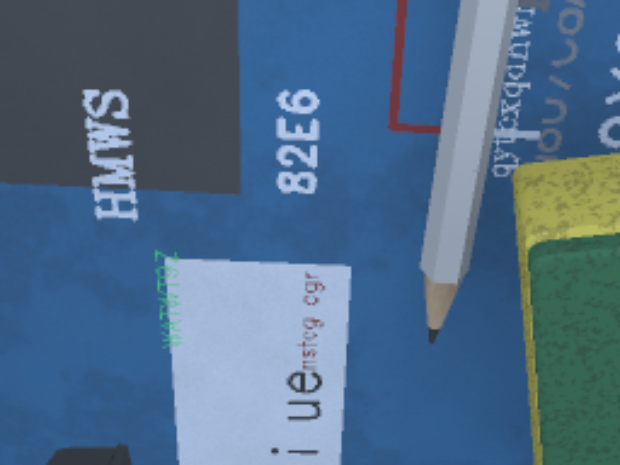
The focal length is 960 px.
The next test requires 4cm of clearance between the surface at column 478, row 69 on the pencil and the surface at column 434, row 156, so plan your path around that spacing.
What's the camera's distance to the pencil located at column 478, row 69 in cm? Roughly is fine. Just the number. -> 17
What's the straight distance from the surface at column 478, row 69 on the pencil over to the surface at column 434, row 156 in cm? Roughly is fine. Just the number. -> 3
